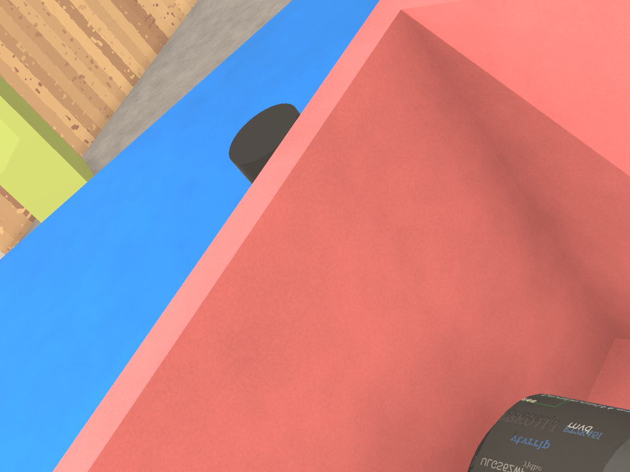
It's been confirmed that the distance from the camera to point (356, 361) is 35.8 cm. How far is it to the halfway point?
17.9 cm
